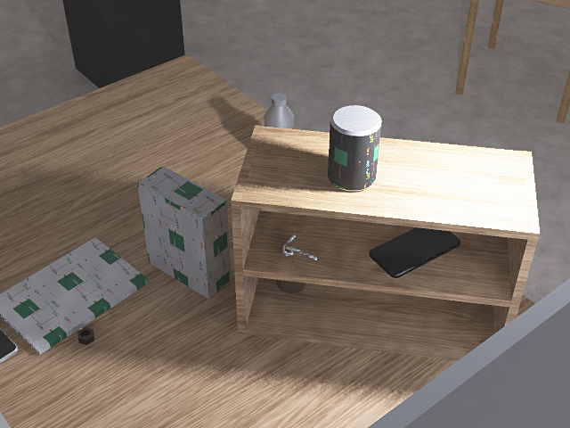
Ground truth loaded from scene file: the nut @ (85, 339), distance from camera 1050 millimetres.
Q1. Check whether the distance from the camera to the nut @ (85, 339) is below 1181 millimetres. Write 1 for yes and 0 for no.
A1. 1

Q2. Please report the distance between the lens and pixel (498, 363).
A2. 589 millimetres

